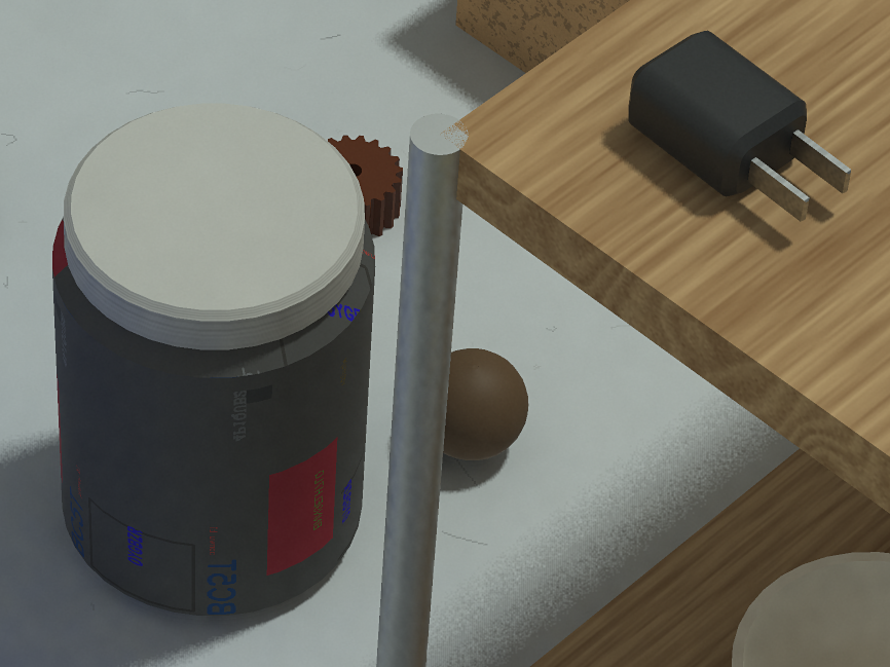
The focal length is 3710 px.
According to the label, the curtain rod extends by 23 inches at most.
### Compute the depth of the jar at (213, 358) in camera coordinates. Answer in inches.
37.6 inches

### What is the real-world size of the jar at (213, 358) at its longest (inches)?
5.6 inches

